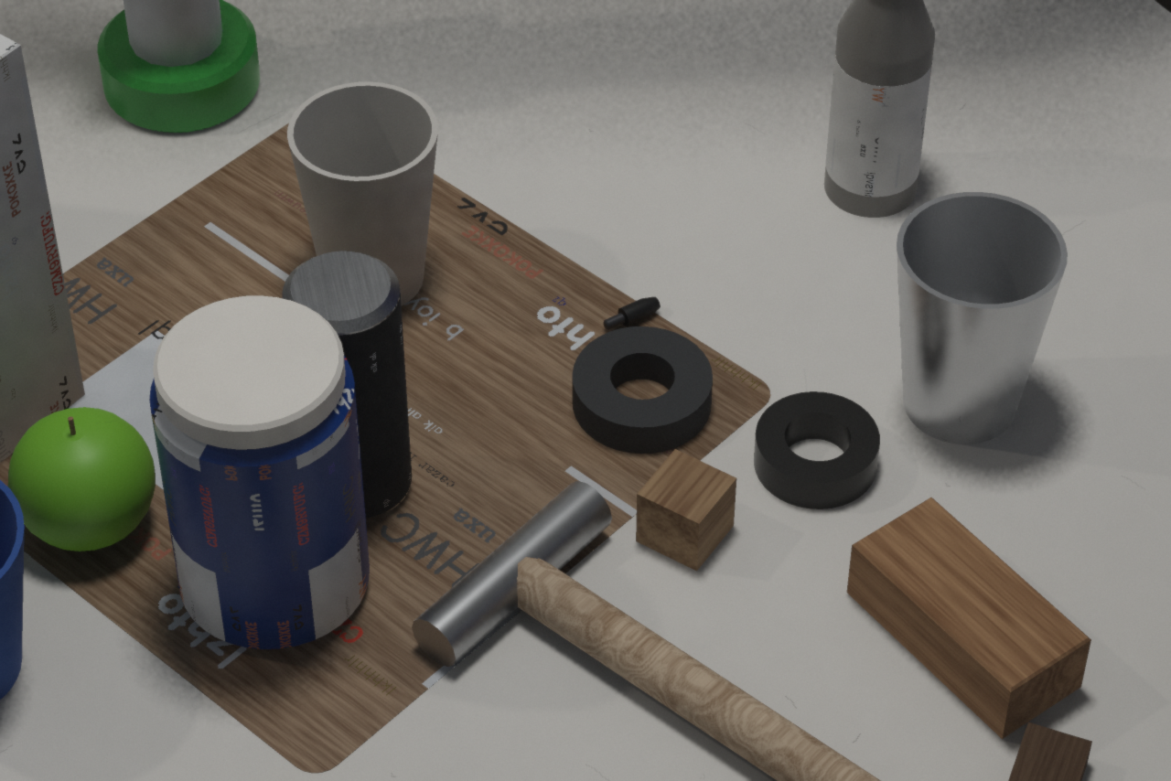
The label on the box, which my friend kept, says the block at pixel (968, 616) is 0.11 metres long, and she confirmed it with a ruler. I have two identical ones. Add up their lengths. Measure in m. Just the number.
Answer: 0.22
